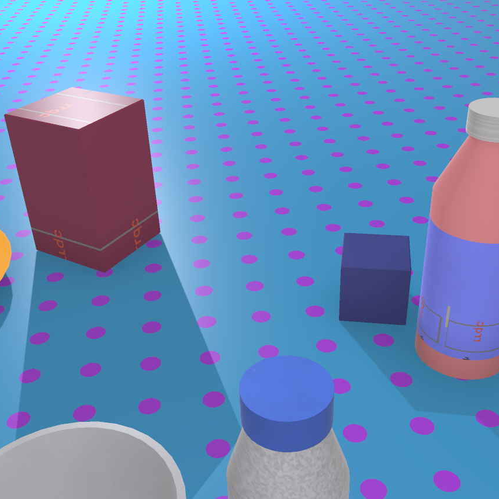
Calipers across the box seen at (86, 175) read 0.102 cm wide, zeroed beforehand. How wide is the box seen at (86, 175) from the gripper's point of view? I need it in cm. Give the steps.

0.102 cm can't be right, so I'll go by the picture.
Distance from the camera: about 51.9 cm
Endpoints: (23, 195), (151, 164)
Size in pixels = sqrt((151 - 23)^2 + (195 - 164)^2) = 132 px
Focal length: about 660 px
Real size = distance from the camera * size in pixels / focal length = 51.9 * 132 / 660 = 10.4 cm
